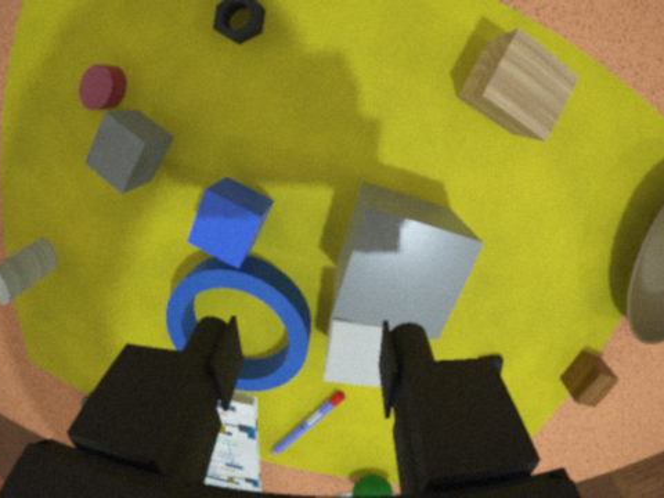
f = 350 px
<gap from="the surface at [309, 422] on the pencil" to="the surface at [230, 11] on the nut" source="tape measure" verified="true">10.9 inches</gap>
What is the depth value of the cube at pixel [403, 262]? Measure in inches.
5.6 inches.
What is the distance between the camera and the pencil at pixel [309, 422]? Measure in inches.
9.7 inches.
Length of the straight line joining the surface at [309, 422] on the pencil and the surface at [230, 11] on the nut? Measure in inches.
10.9 inches.
